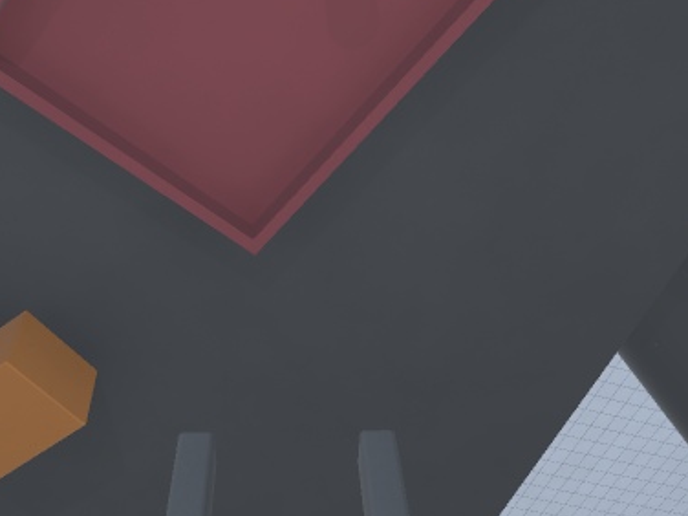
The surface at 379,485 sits 11.1 cm from the camera.
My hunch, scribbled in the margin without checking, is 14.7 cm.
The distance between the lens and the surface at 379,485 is 11.1 cm.
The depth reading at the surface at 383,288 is 24.6 cm.
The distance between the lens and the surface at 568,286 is 25.8 cm.
